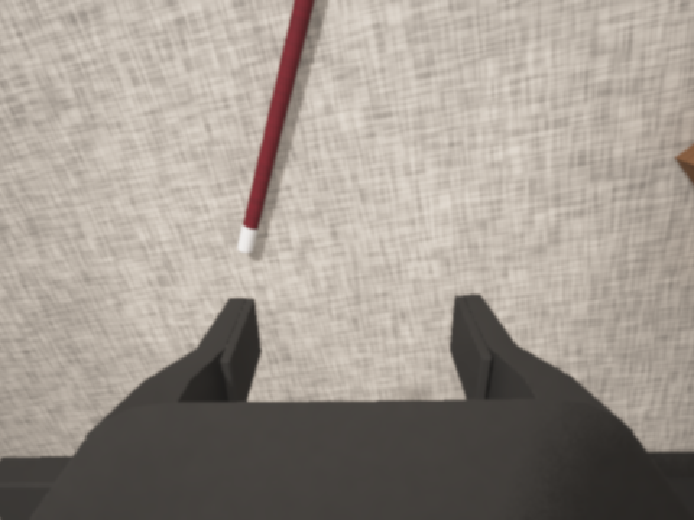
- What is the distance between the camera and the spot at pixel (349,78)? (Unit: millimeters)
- 170 mm
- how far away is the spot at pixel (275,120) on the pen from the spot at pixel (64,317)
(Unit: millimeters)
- 164 mm
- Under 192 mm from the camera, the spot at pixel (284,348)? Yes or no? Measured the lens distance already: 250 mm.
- No
